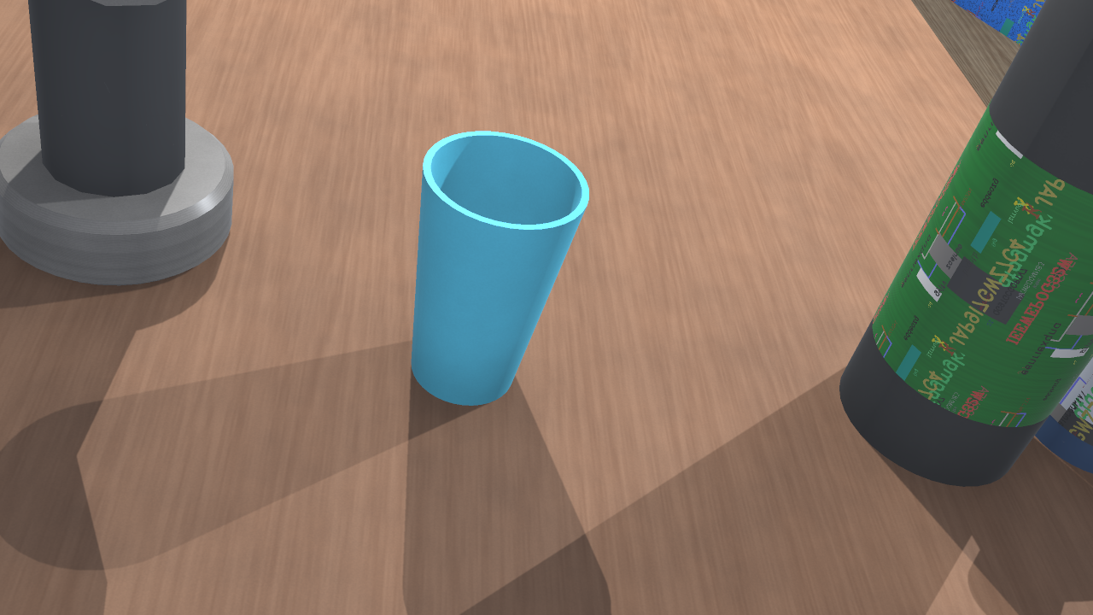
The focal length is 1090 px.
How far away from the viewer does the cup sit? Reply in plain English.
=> Maybe 405 mm.
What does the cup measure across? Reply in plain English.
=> Close to 56 mm.
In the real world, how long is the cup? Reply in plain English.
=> Somewhere around 113 mm.
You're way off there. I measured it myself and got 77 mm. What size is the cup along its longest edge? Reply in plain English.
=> It's 77 mm long.
